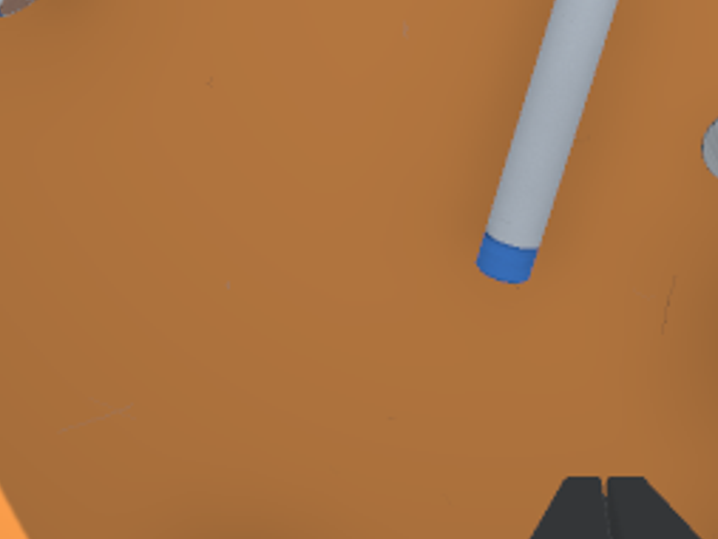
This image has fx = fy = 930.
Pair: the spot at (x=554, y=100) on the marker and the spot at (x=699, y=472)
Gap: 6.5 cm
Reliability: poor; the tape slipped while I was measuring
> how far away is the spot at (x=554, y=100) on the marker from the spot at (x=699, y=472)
11.9 cm
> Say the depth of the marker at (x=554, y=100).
20.6 cm
